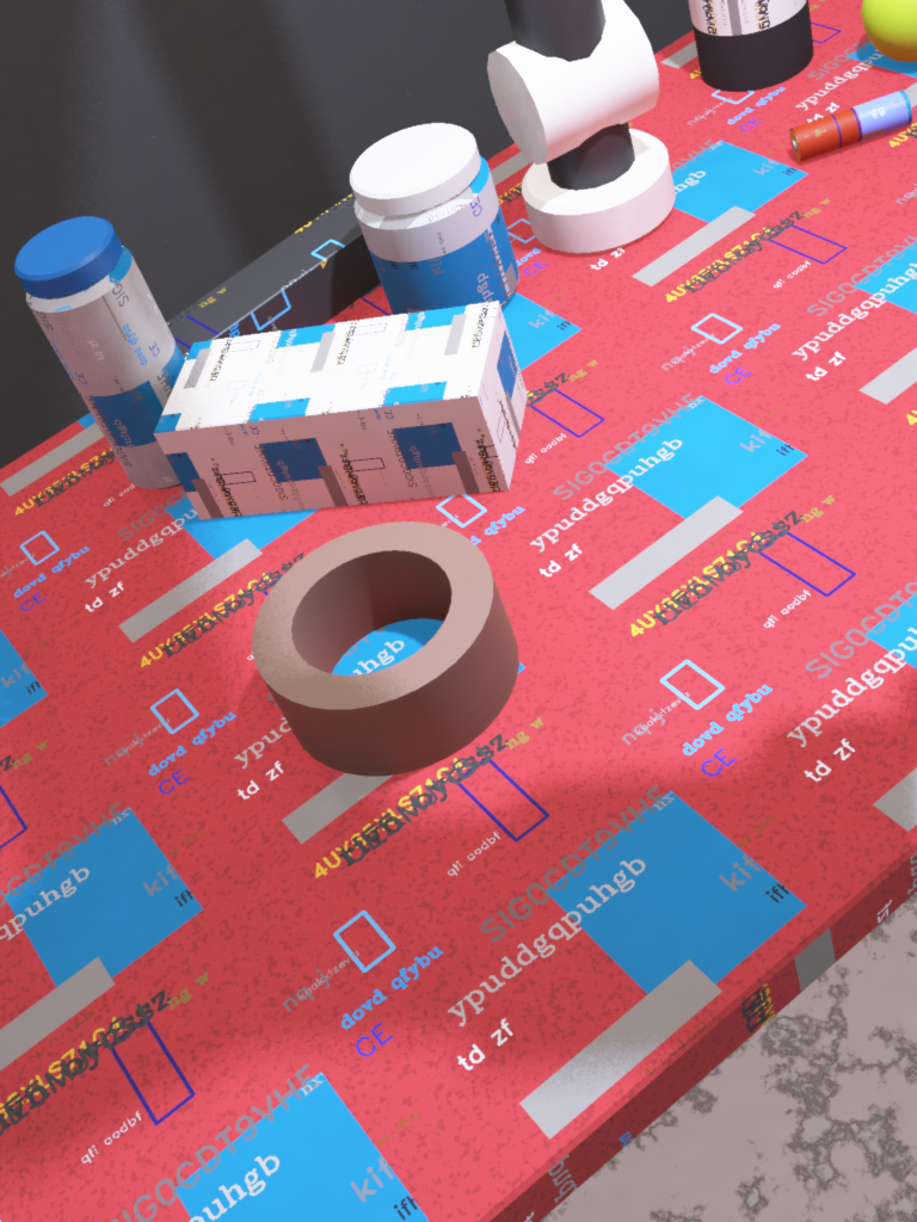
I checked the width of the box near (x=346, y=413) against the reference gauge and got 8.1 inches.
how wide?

8.1 inches

